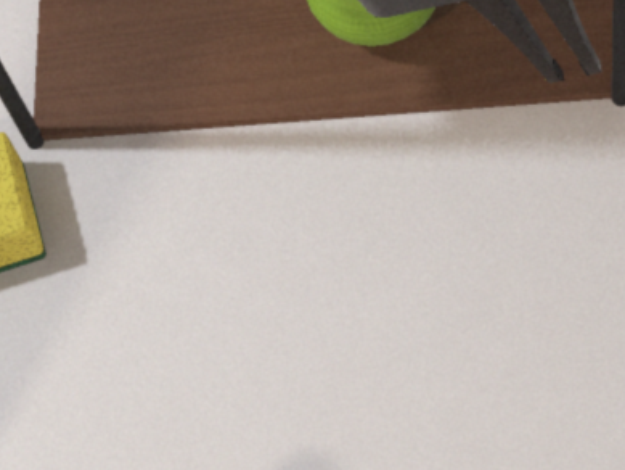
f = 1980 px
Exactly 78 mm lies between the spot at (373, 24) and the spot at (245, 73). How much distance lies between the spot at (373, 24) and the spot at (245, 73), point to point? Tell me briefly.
You said it's 78 mm.
